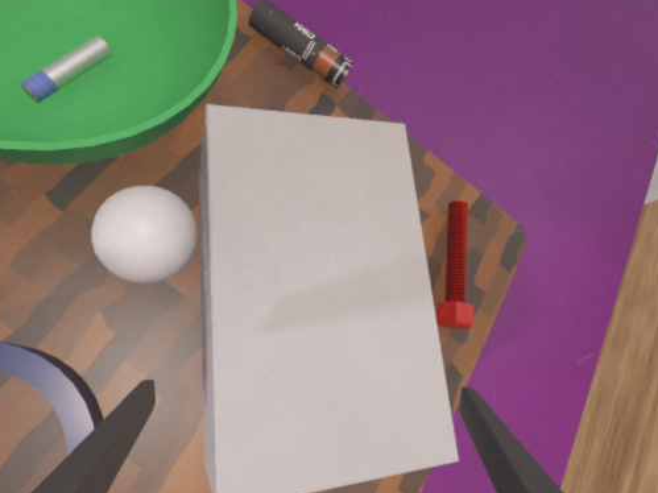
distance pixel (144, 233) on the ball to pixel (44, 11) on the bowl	14.5 cm
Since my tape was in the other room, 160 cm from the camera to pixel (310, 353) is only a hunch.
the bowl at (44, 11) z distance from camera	21.3 cm
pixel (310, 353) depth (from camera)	14.5 cm
